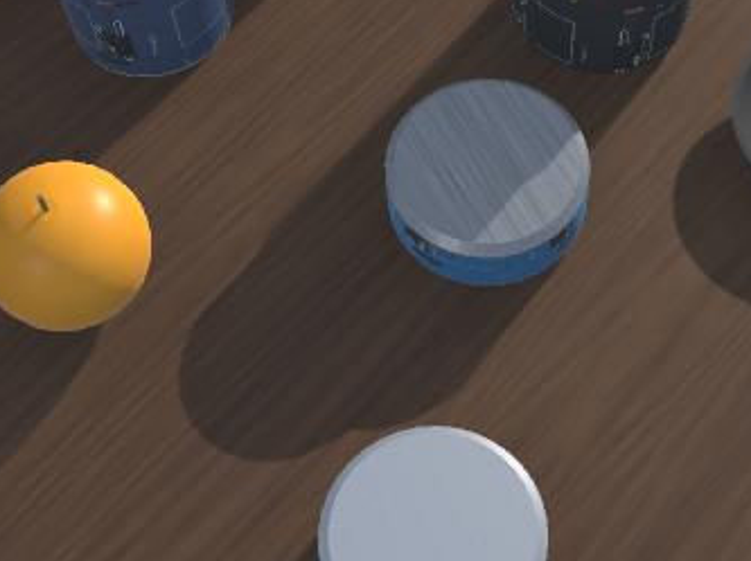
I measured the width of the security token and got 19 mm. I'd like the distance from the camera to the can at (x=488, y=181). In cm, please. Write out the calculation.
Physical size ≈ 8.2 cm
Opposite edges: (386, 182), (587, 182)
Apparent size = 587 − 386 = 201 px
Focal length ≈ 1640 px
Distance from the camera = focal length × physical size ÷ apparent size = 1640 × 8.2 ÷ 201 = 66.9 cm
